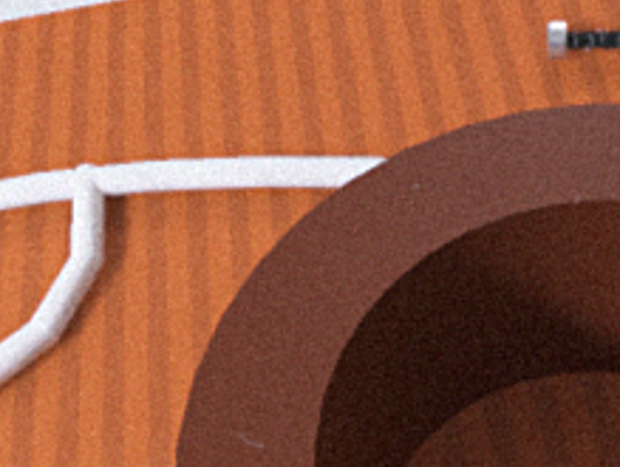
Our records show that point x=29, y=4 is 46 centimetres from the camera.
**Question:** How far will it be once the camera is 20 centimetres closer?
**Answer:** It works out to 26 centimetres.

